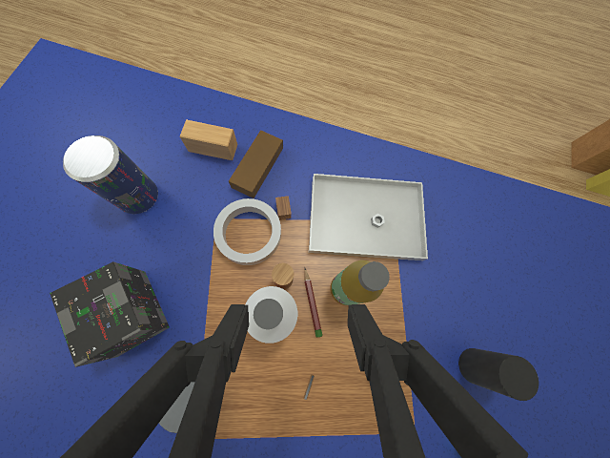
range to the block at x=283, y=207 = 44.9 cm.
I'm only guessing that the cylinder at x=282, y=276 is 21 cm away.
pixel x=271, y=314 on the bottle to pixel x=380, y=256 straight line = 22.8 cm.
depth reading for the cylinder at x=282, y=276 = 37 cm.
